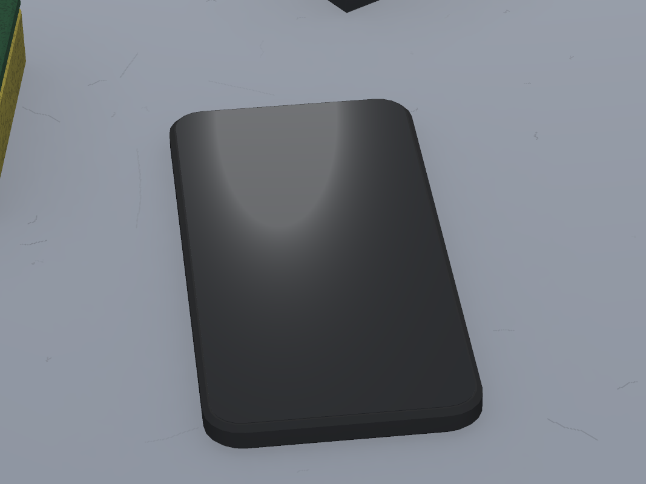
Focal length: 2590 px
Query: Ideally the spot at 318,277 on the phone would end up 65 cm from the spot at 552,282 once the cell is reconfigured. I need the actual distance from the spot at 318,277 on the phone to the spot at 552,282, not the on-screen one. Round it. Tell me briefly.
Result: Straight line: 7 cm.
